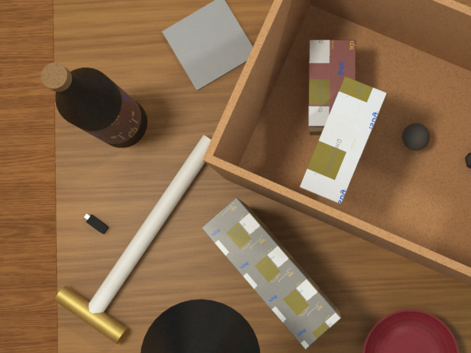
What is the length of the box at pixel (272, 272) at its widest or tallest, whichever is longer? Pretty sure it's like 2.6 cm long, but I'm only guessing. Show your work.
Depth: about 103.0 cm
Opposite edges: (219, 211), (324, 332)
Size in pixels = sqrt((324 - 219)^2 + (332 - 211)^2) = 160 px
Focal length: about 820 px
Real size = depth * size in pixels / focal length = 103.0 * 160 / 820 = 20.1 cm
